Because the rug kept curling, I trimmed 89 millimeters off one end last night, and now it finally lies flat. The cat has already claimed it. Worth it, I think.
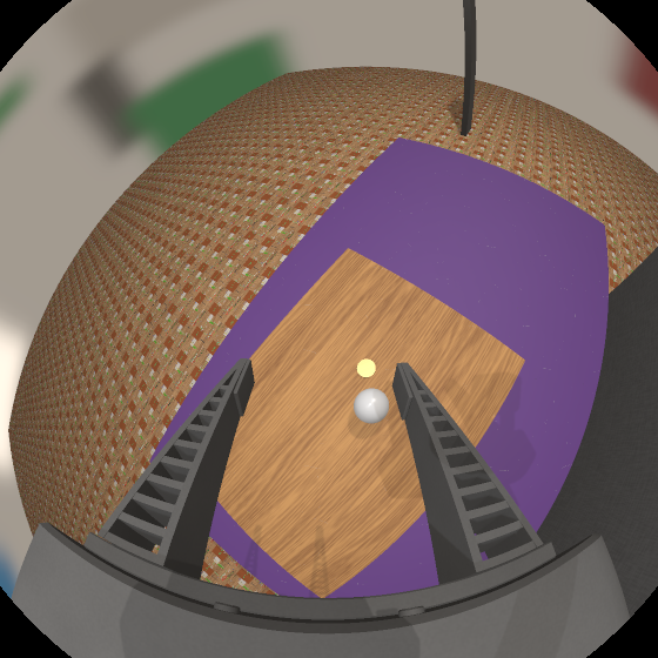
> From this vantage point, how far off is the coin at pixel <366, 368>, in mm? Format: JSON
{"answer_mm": 338}
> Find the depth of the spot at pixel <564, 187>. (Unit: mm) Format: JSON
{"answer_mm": 1120}
